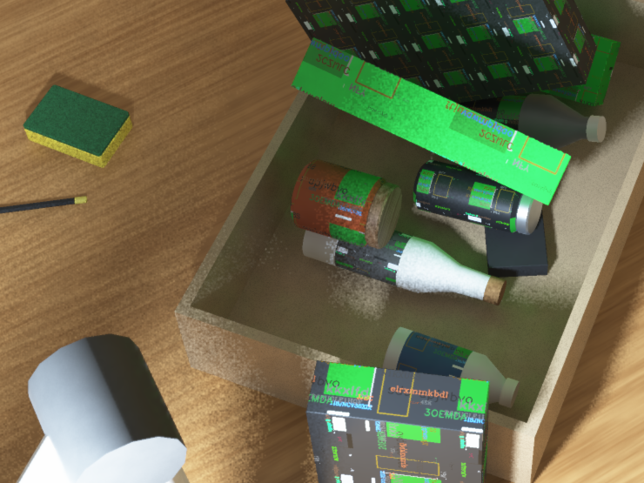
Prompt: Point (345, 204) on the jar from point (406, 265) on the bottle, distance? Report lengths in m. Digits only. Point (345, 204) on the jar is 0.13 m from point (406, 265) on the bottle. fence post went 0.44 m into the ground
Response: 0.13

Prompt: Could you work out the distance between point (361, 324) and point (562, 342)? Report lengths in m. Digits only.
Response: 0.32

